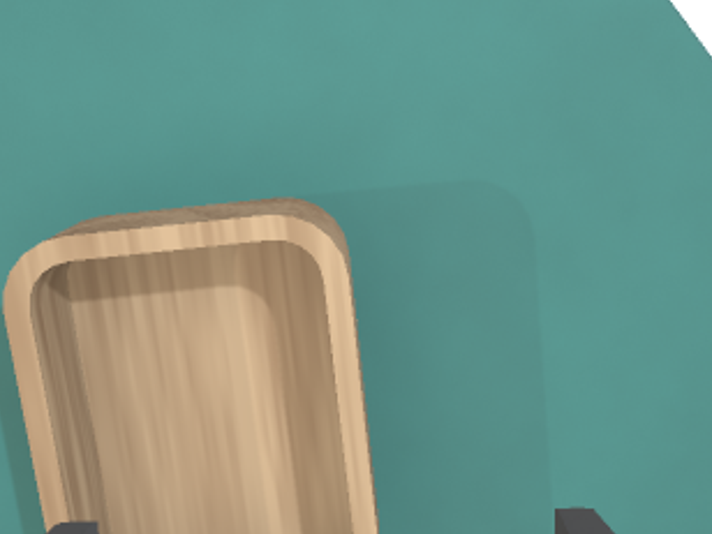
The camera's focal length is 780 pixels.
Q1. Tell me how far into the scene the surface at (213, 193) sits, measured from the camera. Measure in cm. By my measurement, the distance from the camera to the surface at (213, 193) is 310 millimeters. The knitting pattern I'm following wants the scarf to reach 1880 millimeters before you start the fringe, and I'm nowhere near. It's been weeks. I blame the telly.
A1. 31 centimeters, as you mentioned.

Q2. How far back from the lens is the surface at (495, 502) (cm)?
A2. It's 34.3 centimeters away.

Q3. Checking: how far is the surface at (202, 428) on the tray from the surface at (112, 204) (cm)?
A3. I get 9.9 centimeters.

